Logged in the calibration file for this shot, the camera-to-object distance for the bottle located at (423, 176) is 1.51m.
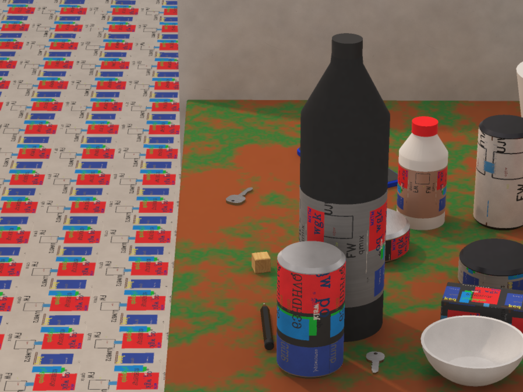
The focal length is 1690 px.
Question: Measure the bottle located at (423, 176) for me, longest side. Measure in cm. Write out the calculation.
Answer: Distance ≈ 151.0 cm (from the question)
Opposite edges: (419, 230), (425, 116)
Size in the image = √((425 − 419)² + (230 − 116)²) = 114 px
Physical size = distance × size in the image ÷ focal length = 151.0 × 114 ÷ 1690 = 10.2 cm
